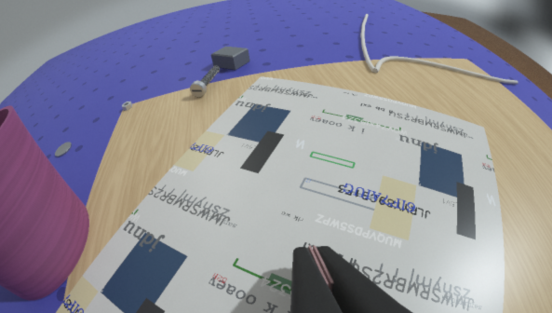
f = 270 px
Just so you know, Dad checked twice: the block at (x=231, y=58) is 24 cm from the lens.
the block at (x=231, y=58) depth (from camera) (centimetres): 24
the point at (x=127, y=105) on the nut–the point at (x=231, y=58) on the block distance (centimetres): 11
